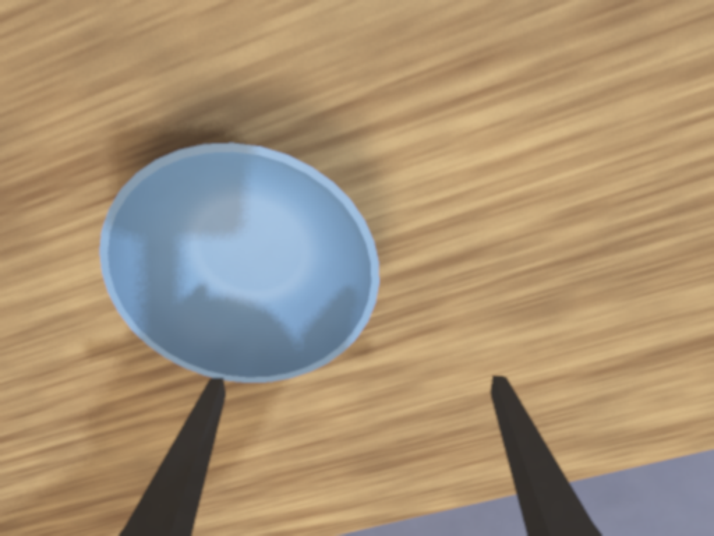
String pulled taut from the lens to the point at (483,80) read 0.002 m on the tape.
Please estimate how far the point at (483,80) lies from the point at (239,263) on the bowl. approx 0.125 m
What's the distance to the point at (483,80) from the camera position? It looks closer to 0.212 m, so I'd double-check that 0.002 m.
